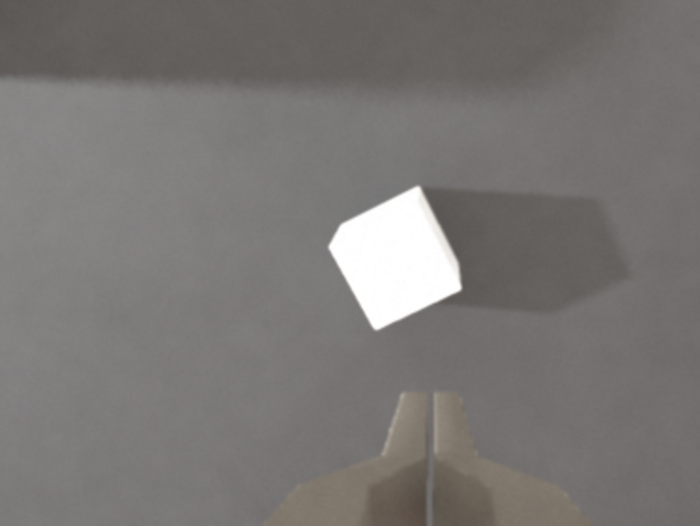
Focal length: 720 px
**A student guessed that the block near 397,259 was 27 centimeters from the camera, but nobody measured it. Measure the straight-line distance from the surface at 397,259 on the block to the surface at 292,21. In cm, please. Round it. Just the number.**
9

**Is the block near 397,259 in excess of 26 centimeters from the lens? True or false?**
false

